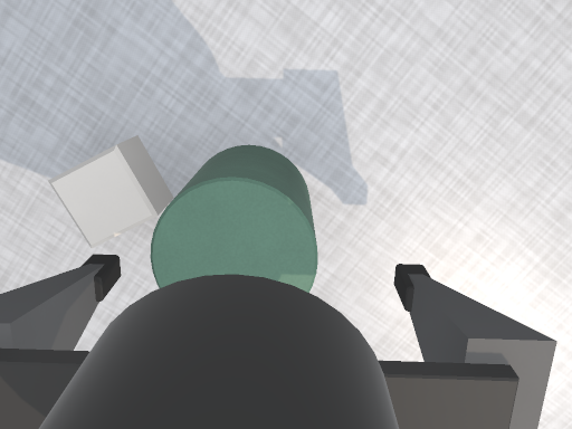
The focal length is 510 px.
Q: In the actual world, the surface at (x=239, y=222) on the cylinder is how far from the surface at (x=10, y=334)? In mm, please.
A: 65 millimetres.
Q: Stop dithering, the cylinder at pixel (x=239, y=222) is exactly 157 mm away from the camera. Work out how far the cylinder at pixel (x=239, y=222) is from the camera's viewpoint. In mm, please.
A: 157 millimetres.
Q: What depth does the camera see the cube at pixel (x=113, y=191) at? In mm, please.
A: 192 millimetres.
